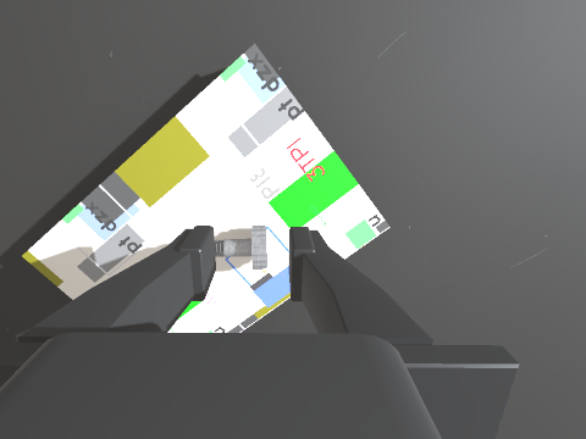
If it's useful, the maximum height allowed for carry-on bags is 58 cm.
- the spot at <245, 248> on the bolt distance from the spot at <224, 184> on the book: 4 cm
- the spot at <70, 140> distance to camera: 19 cm
